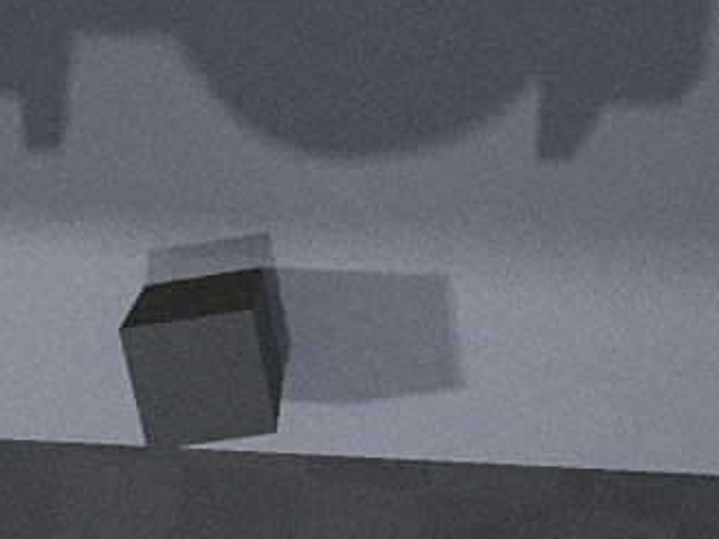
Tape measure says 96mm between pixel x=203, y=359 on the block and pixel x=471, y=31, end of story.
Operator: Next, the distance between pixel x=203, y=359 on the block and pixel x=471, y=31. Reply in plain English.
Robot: It's 96mm.
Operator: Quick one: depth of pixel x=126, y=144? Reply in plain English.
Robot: Depth: 224mm.
